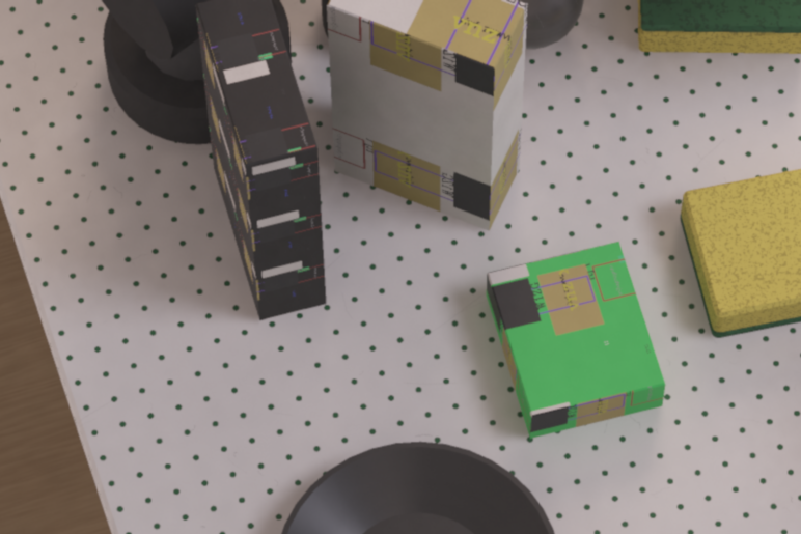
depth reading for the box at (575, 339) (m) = 1.81
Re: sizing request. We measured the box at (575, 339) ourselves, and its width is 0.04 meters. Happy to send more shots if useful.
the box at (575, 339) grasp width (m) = 0.04
